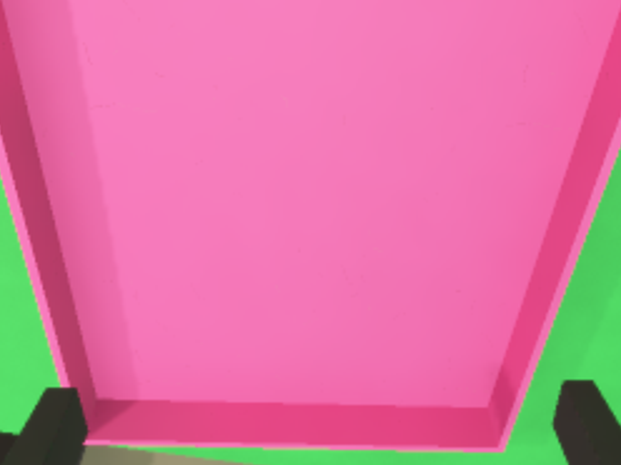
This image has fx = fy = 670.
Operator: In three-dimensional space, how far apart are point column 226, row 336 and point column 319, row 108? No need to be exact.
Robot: 12 centimetres
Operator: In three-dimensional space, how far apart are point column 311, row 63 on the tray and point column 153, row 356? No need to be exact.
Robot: 16 centimetres
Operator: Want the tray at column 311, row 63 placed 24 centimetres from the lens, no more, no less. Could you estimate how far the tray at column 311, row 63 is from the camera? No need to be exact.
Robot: 22 centimetres
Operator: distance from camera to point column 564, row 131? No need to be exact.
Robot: 24 centimetres
